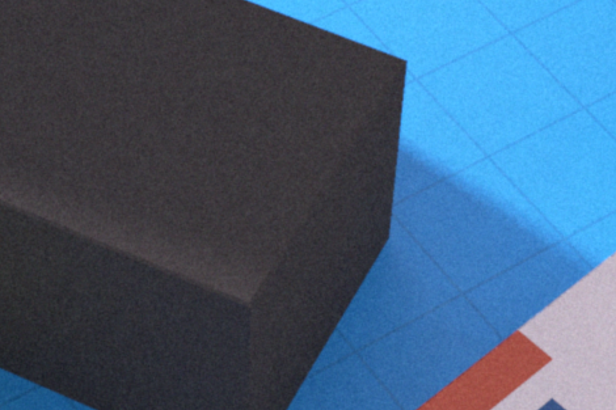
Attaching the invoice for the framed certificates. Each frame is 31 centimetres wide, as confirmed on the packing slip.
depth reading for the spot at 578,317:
54 centimetres
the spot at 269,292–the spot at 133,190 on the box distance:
4 centimetres
